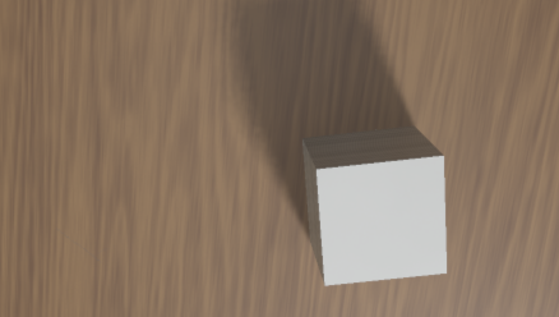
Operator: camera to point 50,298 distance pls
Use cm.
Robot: 35.3 centimetres
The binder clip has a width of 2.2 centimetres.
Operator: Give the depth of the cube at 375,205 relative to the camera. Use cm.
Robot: 30.9 centimetres
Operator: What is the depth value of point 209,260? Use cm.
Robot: 35.4 centimetres
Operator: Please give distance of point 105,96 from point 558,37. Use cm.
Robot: 16.7 centimetres
